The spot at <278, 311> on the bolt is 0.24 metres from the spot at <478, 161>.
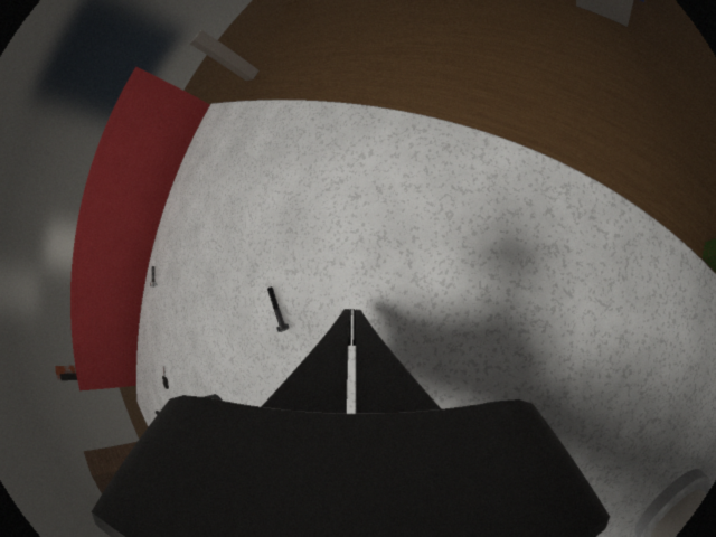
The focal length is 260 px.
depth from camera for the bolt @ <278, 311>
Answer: 0.26 metres
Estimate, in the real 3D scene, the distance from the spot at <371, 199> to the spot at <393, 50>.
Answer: 1.568 metres
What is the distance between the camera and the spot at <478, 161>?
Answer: 0.188 metres
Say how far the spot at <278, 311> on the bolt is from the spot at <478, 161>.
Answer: 0.24 metres
